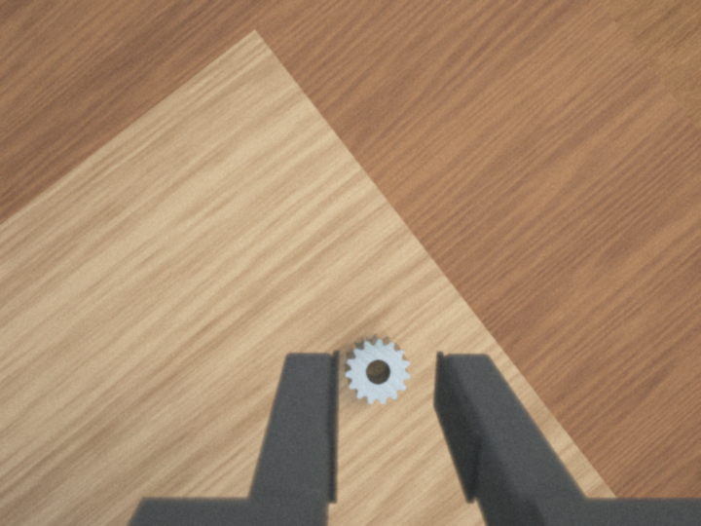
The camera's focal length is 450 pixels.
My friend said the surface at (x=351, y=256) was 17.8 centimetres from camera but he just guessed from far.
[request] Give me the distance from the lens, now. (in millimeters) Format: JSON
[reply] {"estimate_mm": 212}
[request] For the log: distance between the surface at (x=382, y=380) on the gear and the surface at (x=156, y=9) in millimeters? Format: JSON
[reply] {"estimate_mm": 195}
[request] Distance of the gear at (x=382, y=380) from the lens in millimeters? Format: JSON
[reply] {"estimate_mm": 204}
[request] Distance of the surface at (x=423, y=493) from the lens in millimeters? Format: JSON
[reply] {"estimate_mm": 217}
